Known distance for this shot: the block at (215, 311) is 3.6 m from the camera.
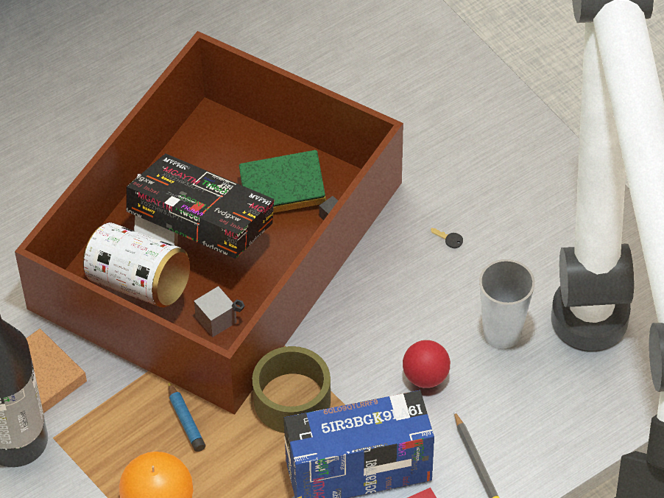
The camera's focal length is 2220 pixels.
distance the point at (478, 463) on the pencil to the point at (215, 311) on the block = 0.5 m
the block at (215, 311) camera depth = 3.6 m
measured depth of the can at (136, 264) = 3.52 m
